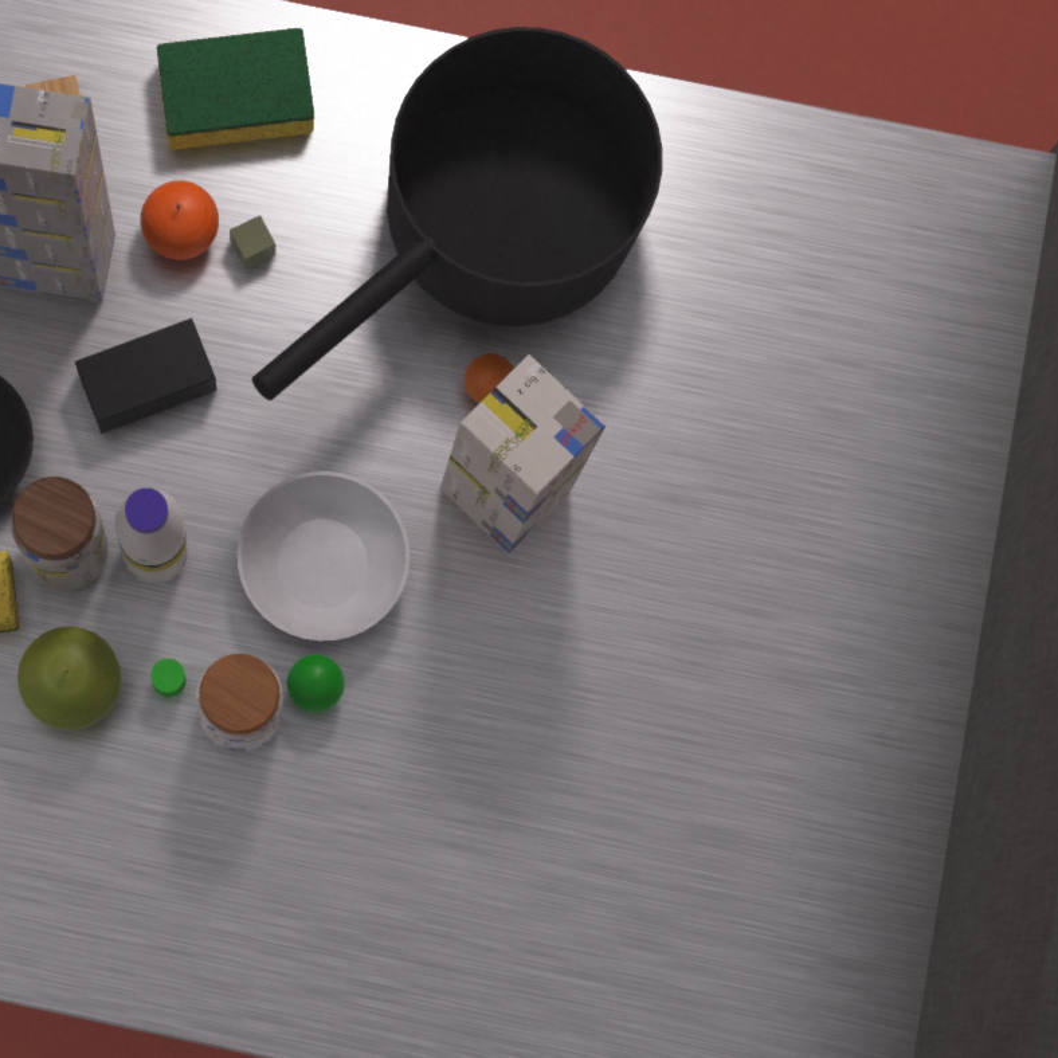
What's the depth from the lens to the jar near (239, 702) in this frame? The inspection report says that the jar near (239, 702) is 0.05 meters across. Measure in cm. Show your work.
Actual size = 5.0 cm (from the question)
Edge pixels: (196, 702), (282, 702)
Size in the image = 282 - 196 = 86 px
Focal length ≈ 2570 px
Distance from the camera = focal length × actual size / size in the image = 2570 × 5.0 / 86 = 149.4 cm
